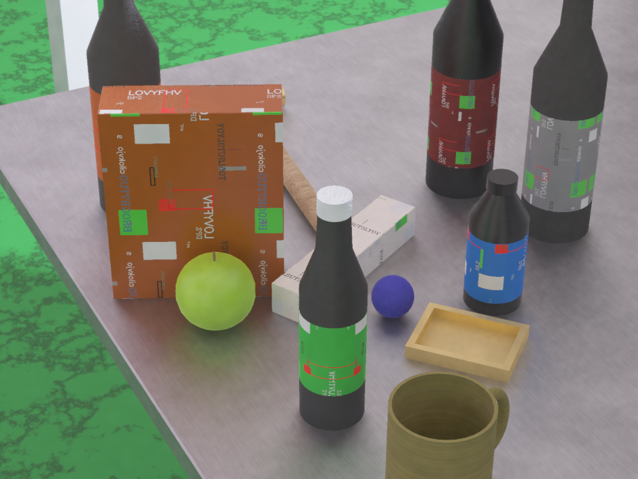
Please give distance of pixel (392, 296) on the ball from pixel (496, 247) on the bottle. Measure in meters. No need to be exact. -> around 0.1 meters
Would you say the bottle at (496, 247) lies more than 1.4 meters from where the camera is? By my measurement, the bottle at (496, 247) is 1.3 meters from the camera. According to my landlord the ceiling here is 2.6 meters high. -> no
